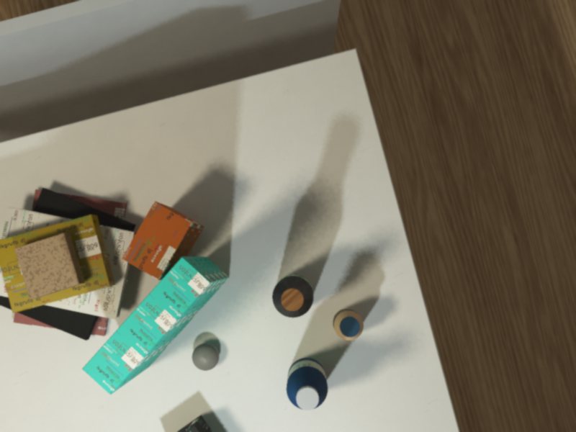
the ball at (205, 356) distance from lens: 1.41 metres.
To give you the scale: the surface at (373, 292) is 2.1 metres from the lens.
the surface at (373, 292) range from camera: 2.1 metres.
